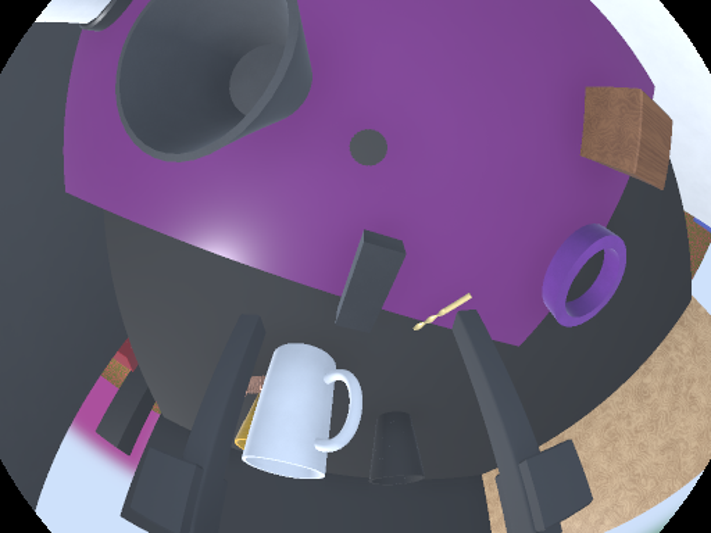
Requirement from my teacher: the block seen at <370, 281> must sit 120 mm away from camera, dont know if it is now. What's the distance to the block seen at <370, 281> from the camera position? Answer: about 163 mm
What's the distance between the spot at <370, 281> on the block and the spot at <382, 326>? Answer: about 66 mm
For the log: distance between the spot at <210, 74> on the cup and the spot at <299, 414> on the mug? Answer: about 233 mm
